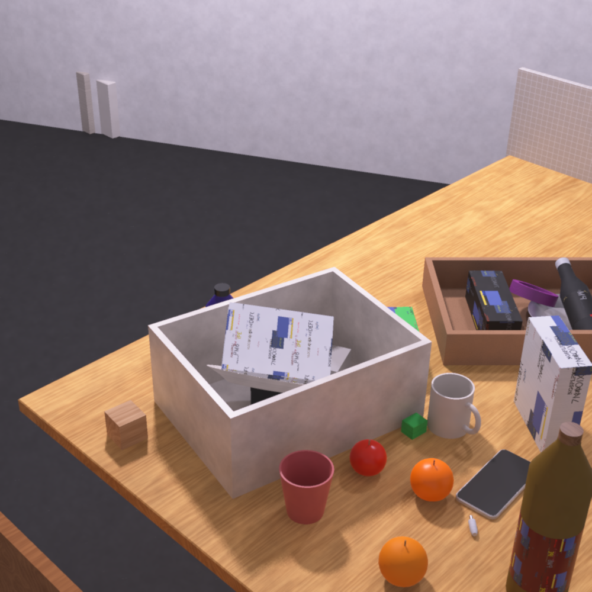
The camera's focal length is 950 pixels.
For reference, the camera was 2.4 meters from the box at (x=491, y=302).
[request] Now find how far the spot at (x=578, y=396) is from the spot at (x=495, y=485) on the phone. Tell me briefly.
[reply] Straight line: 0.25 meters.
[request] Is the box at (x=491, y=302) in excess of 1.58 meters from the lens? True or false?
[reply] True.
